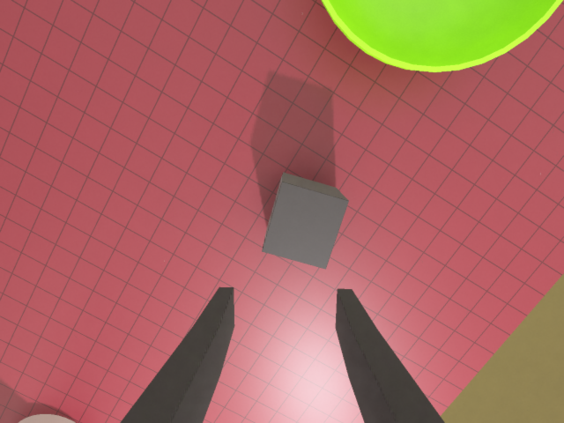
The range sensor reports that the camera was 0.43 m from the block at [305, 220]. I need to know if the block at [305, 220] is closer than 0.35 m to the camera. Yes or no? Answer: No
